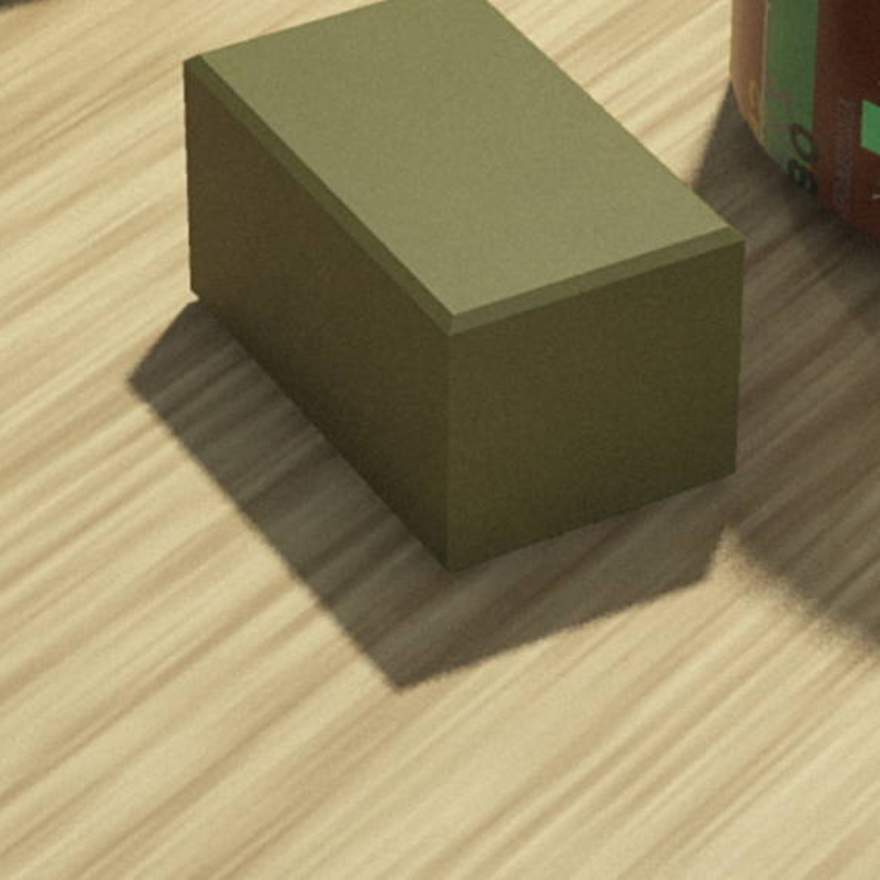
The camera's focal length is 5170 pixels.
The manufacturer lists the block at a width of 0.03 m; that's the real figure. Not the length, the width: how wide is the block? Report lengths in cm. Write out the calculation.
Physical span = 3.0 cm (as stated)
There's nothing to calculate: the width is 3.0 cm.
